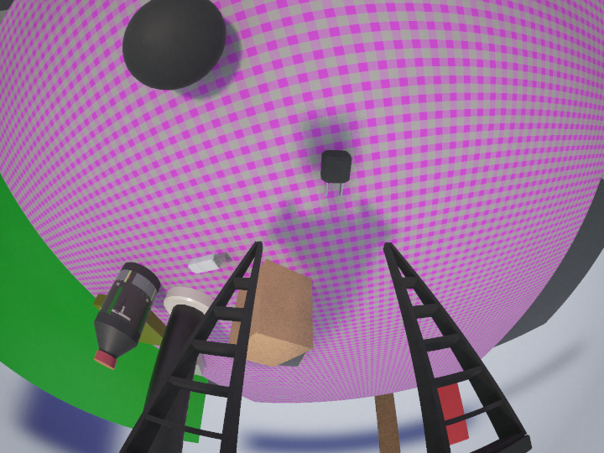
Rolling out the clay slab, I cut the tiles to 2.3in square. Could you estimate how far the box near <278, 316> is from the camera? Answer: 9in
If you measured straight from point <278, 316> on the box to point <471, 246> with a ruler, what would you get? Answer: 10in
